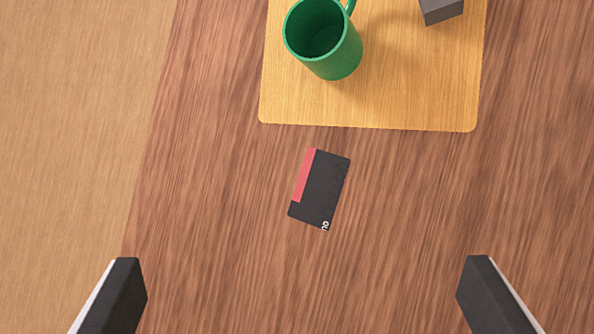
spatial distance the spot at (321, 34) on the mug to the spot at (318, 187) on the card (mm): 177
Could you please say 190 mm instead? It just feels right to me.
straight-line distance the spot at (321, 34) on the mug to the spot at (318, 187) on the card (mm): 177
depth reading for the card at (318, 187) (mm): 456
